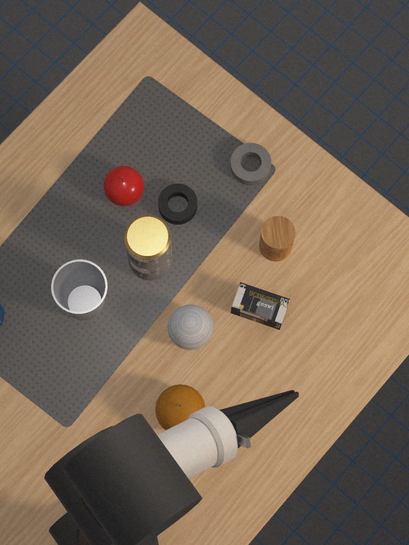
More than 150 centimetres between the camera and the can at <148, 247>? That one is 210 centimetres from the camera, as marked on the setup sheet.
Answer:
yes
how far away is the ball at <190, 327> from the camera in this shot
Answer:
213 centimetres
